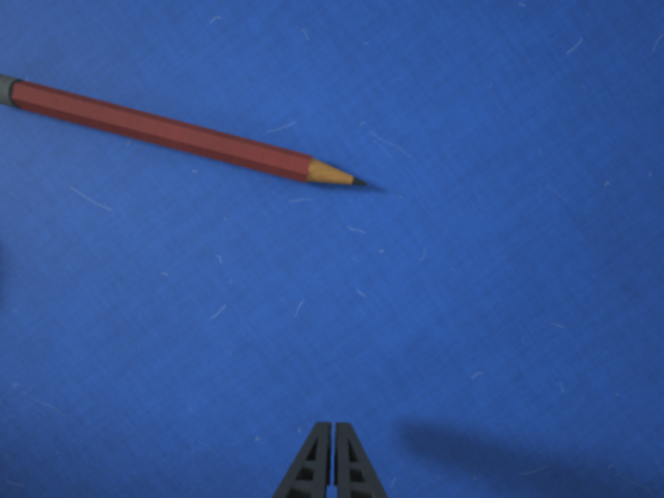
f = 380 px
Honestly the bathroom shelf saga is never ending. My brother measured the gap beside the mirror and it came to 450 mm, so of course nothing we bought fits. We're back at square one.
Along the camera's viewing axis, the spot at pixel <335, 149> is 137 mm out.
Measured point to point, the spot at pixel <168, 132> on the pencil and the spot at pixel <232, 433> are 110 mm apart.
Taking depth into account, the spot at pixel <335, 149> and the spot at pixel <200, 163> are 48 mm apart.
